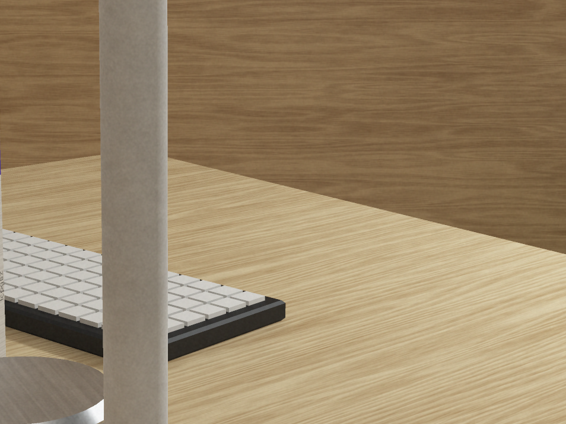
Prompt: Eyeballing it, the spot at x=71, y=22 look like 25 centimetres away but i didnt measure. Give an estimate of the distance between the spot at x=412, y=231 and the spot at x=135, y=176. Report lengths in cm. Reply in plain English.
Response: Around 85.2 centimetres.

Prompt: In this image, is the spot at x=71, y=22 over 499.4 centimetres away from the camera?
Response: no

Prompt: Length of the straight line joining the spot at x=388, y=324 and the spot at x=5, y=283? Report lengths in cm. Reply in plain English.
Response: Close to 25.3 centimetres.

